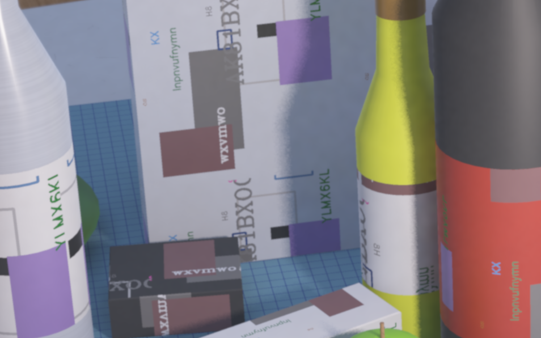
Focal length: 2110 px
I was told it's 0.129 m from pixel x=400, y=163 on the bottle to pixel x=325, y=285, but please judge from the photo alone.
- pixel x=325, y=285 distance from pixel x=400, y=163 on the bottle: 0.165 m
